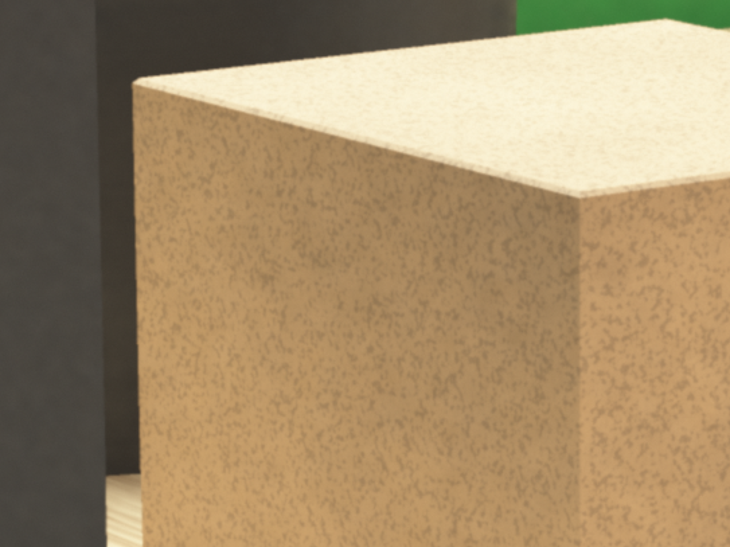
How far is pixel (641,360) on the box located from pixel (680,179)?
roughly 2.7 centimeters
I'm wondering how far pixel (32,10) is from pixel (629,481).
roughly 16.7 centimeters
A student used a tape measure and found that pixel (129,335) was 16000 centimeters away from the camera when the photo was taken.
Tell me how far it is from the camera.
About 88.4 centimeters, going by the photo. Is 16000 centimeters a typo?
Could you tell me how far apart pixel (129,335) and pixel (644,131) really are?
roughly 15.4 centimeters
